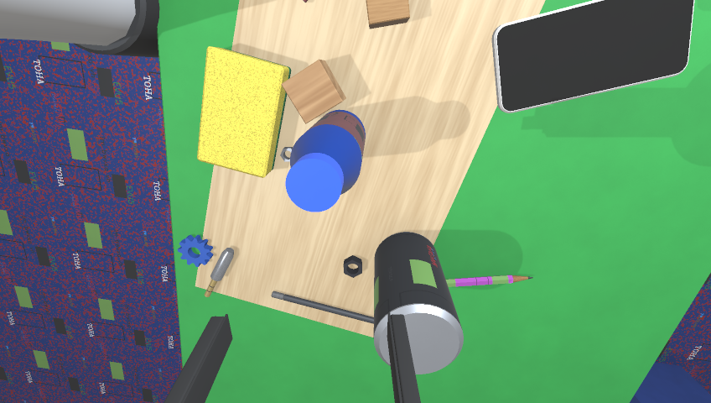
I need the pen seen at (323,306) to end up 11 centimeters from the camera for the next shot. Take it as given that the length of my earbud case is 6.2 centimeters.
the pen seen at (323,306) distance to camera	38 centimeters
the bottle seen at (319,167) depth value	17 centimeters
